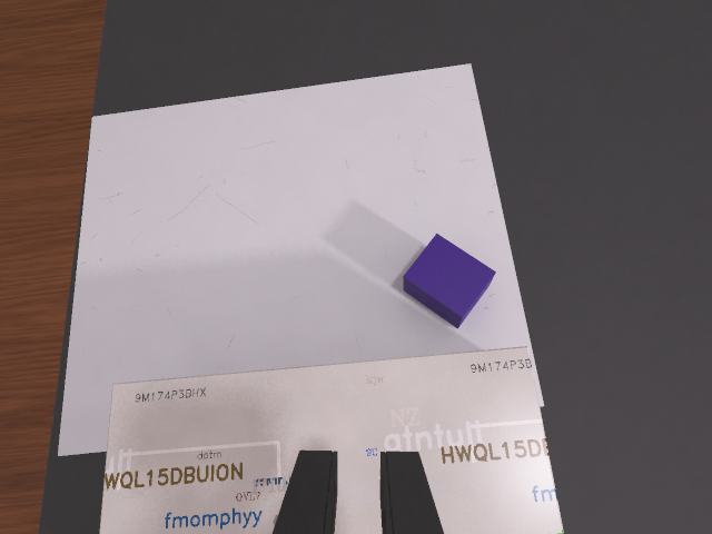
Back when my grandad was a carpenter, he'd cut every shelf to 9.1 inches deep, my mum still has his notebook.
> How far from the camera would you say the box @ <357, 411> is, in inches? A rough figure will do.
Approx. 10 inches
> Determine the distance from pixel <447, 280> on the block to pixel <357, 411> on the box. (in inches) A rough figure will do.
Approx. 4 inches
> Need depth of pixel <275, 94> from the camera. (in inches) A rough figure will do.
Approx. 15 inches
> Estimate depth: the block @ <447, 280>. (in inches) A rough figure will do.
Approx. 12 inches
